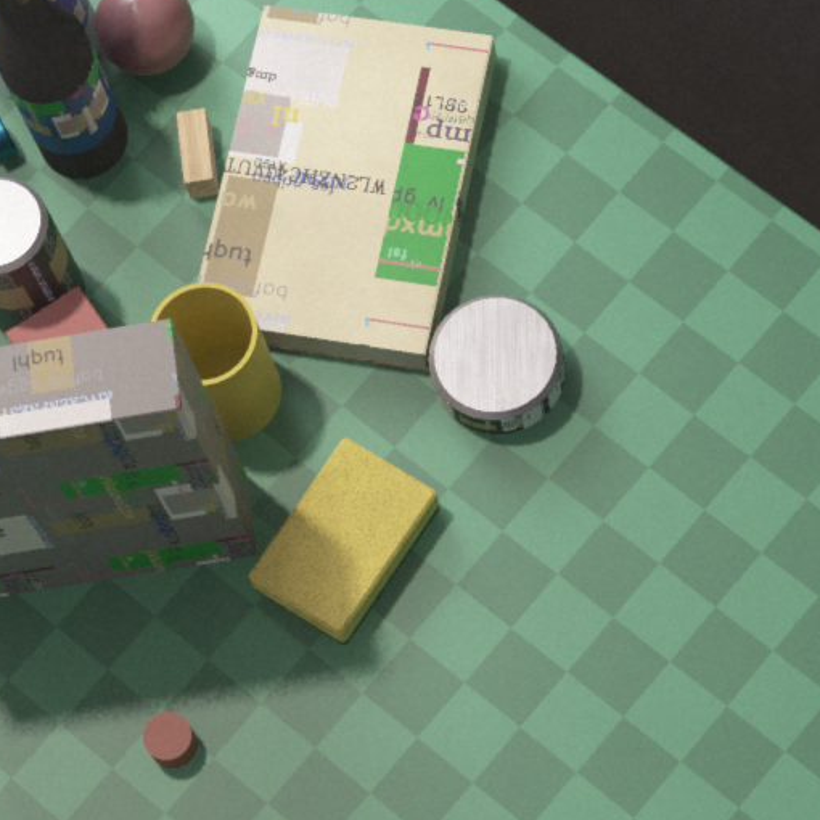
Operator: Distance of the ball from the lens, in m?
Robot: 2.03
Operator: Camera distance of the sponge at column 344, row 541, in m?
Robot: 1.93
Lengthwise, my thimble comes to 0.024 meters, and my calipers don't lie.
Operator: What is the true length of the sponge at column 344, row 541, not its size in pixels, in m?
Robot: 0.11
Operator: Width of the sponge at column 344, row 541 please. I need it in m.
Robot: 0.08
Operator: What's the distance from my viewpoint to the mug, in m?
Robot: 2.01
